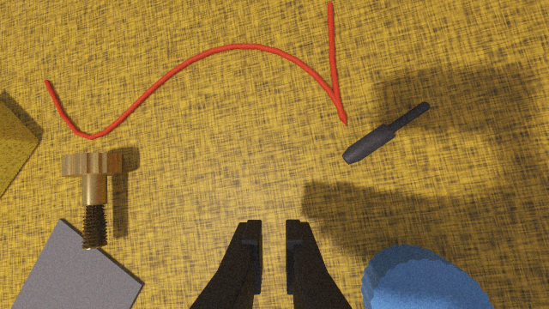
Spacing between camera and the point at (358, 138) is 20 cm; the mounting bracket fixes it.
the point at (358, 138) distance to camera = 20 cm.
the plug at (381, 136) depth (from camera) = 18.2 cm.
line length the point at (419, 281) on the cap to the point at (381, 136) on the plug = 10.6 cm.
